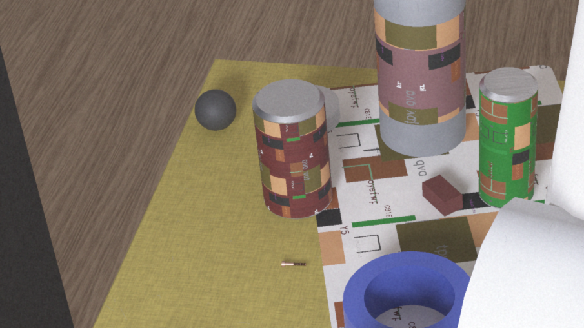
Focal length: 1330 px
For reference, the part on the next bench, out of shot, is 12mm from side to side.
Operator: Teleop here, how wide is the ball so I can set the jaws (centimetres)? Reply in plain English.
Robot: I'd say 4.2 cm.
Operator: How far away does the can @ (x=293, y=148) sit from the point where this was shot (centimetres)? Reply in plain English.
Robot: The camera is 120.3 cm from the can @ (x=293, y=148).
